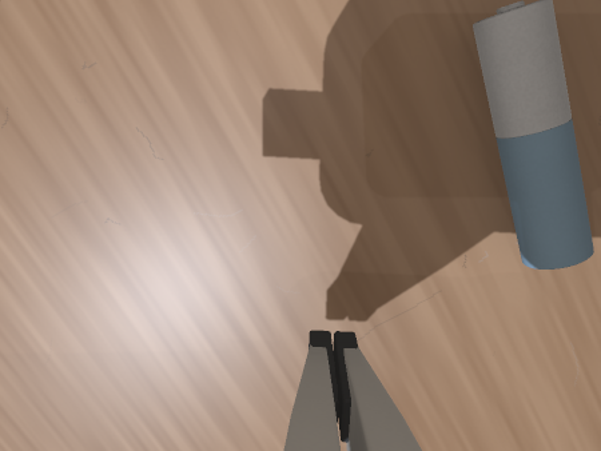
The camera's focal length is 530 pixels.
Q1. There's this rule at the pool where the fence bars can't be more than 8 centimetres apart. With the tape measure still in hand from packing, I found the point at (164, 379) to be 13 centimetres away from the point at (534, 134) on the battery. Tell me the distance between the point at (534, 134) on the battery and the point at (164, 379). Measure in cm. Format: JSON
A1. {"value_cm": 13}

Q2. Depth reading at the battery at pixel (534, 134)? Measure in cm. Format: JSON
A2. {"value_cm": 13}

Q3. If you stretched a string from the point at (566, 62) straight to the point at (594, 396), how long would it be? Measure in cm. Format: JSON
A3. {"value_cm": 11}

